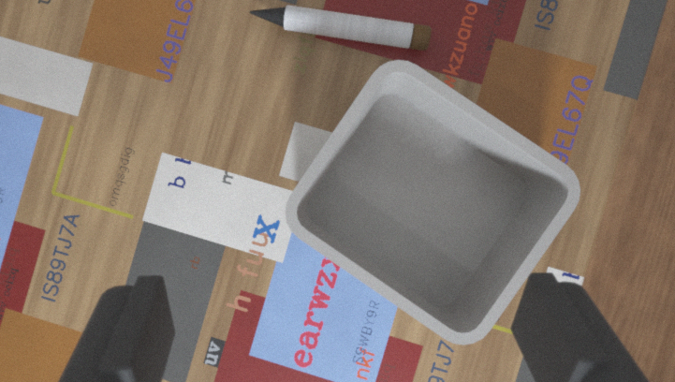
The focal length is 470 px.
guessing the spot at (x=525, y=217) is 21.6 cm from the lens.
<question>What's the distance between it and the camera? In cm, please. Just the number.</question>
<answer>22.1</answer>
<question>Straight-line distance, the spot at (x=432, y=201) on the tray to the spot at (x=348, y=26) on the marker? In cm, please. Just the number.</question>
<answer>9.6</answer>
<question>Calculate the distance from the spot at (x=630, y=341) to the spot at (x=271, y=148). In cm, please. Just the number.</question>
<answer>104.4</answer>
